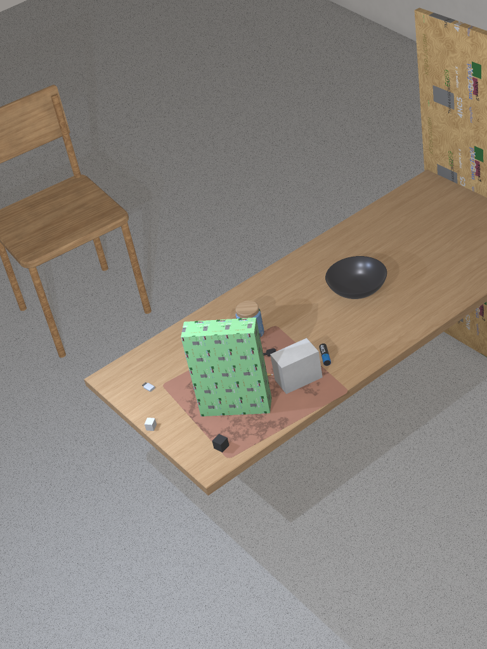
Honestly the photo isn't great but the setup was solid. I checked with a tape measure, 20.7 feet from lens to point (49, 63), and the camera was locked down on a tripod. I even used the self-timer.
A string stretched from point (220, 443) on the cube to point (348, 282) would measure 2.4 feet.
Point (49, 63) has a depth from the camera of 20.7 feet.
